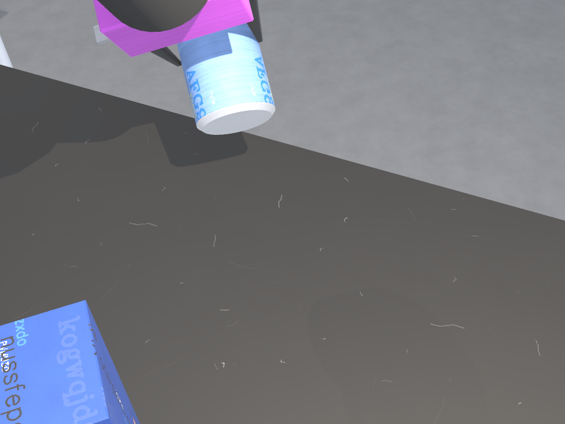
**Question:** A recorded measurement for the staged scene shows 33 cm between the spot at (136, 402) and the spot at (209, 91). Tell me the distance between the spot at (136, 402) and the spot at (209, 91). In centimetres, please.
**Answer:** 33

